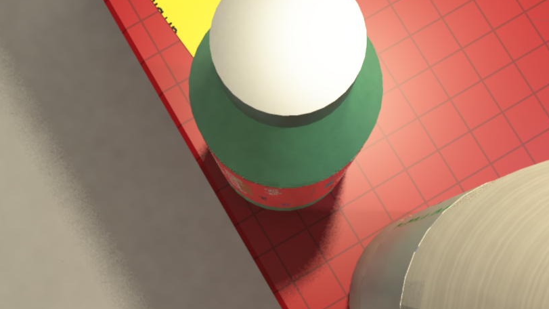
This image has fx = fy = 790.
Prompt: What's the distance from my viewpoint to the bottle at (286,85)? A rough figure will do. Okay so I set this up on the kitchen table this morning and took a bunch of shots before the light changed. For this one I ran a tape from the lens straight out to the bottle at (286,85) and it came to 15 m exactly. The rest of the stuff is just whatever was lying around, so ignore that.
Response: About 15 centimetres, going by the photo. Is 15 m a typo?

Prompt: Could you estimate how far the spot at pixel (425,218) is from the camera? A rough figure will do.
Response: 18 centimetres

